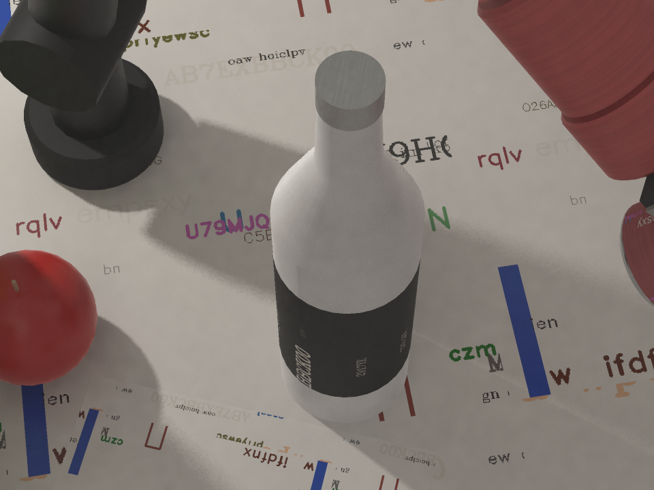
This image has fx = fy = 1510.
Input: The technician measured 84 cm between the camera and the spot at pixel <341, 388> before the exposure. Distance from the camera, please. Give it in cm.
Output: 84 cm
